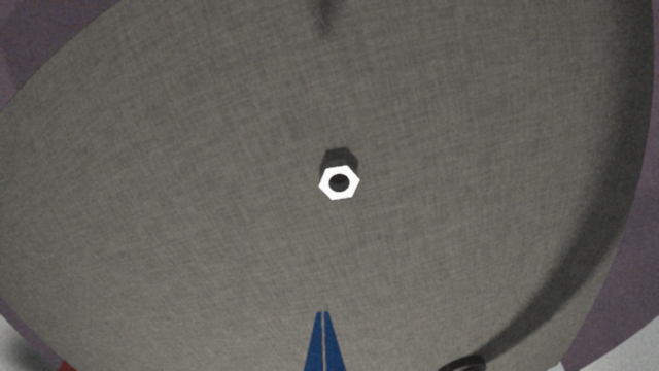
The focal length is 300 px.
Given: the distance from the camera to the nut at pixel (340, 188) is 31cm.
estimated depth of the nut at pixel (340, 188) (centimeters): 31
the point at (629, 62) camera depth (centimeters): 24
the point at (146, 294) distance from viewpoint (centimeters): 41
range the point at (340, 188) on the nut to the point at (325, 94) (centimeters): 10
